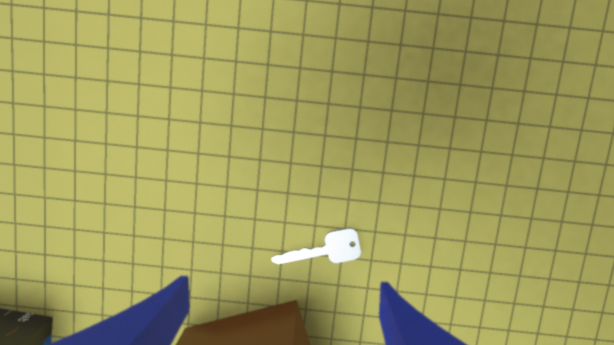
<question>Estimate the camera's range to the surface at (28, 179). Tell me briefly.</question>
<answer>Along the camera's viewing axis, the surface at (28, 179) is 254 millimeters out.</answer>
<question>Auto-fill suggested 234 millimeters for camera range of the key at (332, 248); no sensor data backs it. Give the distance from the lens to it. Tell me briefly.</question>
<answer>Measured from the camera, the key at (332, 248) is 255 millimeters away.</answer>
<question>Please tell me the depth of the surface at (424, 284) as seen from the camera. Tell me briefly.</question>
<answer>Seen from the camera, the surface at (424, 284) lies at a depth of 262 millimeters.</answer>
